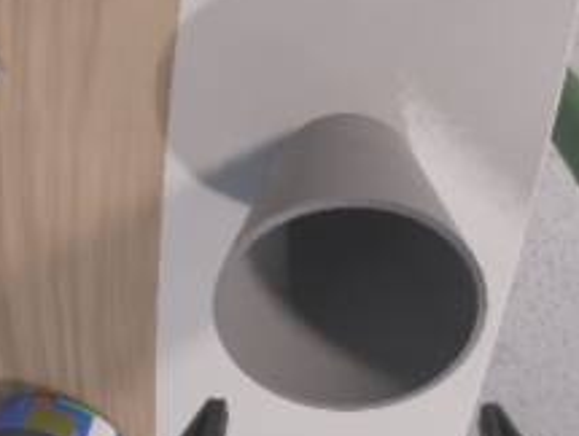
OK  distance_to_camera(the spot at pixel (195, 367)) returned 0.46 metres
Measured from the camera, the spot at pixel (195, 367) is 0.46 metres away.
